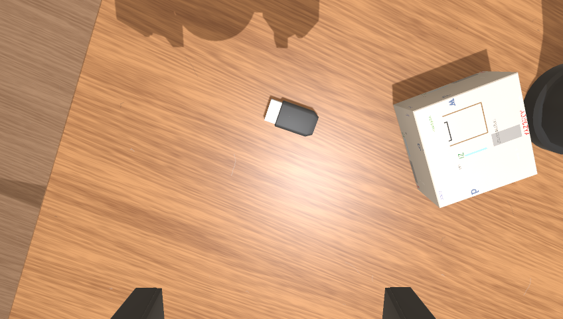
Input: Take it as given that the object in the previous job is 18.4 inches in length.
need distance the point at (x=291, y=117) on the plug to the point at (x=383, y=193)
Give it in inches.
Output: 5.1
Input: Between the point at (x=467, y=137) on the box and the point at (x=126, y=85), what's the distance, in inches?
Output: 12.6
